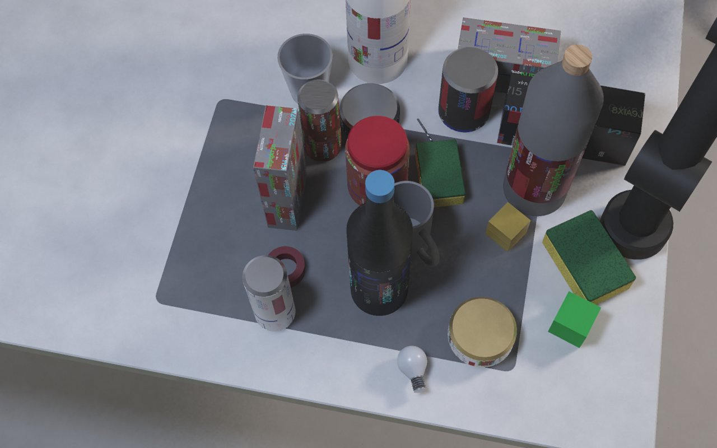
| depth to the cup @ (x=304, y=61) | 135.6 centimeters |
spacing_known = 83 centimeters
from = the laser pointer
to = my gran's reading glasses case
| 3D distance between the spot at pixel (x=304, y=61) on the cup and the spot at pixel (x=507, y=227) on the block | 38.2 centimeters |
